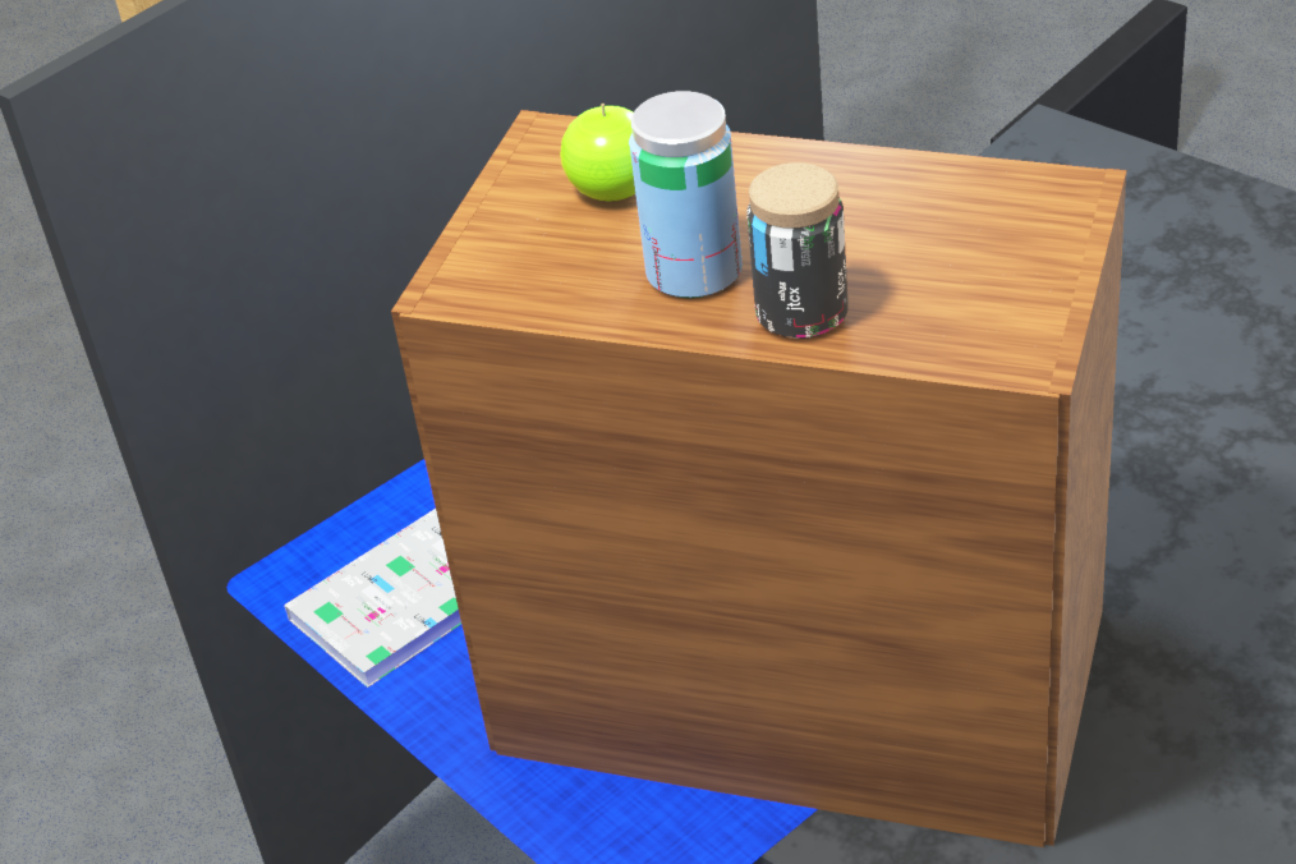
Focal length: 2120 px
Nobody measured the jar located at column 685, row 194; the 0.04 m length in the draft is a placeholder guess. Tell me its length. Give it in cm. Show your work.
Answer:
Distance ≈ 154.5 cm
Edge pixels: (675, 93), (697, 297)
Apparent size = sqrt((697 - 675)^2 + (297 - 93)^2) = 205 px
Real size = distance * apparent size / focal length = 154.5 * 205 / 2120 = 14.9 cm
